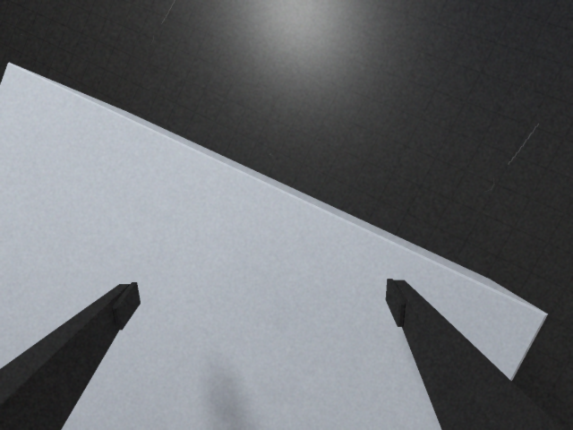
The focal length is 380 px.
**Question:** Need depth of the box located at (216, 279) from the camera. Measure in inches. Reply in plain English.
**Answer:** The box located at (216, 279) sits 5.9 in from the camera.

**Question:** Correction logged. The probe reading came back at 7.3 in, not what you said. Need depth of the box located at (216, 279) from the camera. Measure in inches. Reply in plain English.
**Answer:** The distance between the lens and the box located at (216, 279) is 7.3 in.

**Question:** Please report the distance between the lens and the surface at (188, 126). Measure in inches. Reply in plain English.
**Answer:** The range from the camera to the surface at (188, 126) is 12.4 in.

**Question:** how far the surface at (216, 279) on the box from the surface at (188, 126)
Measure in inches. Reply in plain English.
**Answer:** The distance from the surface at (216, 279) on the box to the surface at (188, 126) is 6.8 in.

